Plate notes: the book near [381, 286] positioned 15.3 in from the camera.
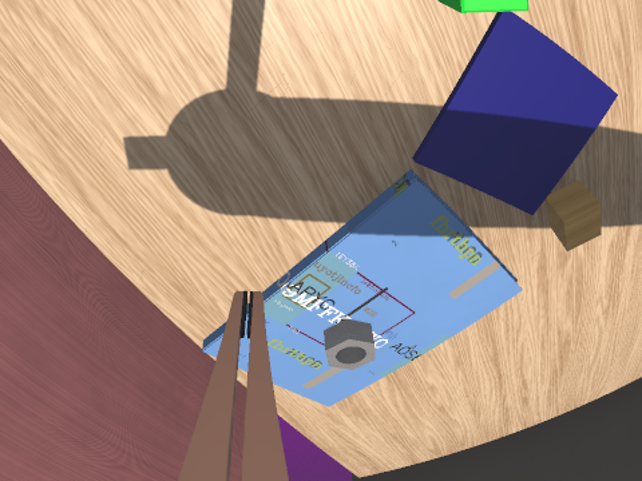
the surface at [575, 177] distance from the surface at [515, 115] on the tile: 4 in
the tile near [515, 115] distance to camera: 11.6 in
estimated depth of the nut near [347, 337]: 15.6 in
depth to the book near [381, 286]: 15.3 in
